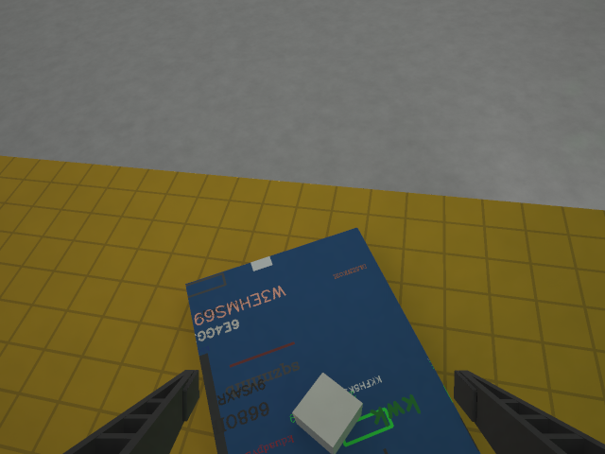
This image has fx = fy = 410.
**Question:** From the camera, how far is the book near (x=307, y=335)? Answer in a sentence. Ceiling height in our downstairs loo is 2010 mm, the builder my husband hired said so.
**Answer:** The book near (x=307, y=335) sits 281 mm from the camera.

